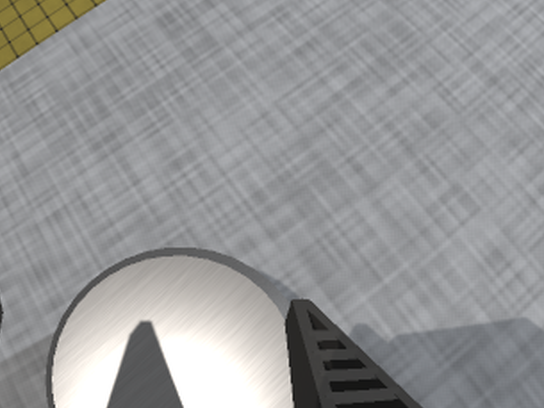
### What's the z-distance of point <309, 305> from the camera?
about 123 millimetres

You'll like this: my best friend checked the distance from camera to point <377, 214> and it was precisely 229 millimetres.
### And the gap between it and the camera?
229 millimetres

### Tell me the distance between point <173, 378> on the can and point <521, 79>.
about 190 millimetres

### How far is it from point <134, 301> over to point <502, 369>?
about 136 millimetres

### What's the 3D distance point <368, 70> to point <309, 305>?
about 151 millimetres

